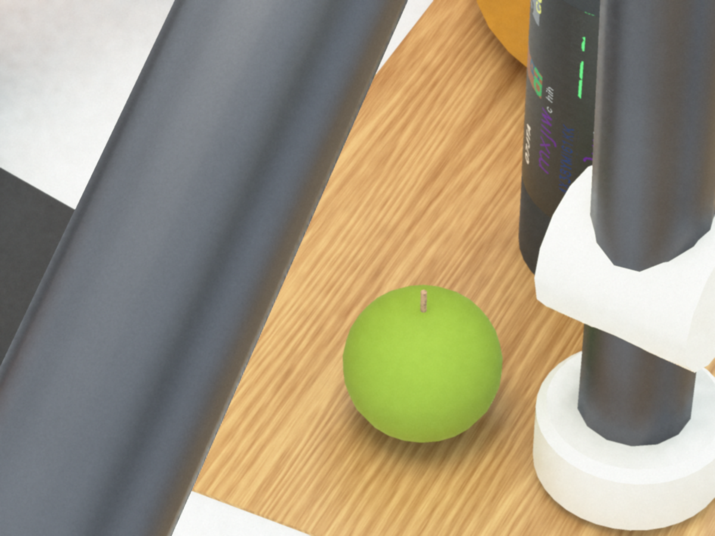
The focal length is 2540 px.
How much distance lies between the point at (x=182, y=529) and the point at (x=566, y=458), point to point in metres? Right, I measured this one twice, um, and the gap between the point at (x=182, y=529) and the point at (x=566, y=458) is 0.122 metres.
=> No need to estimate: it's 0.122 metres.
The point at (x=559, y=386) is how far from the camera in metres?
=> The camera is 0.797 metres from the point at (x=559, y=386).
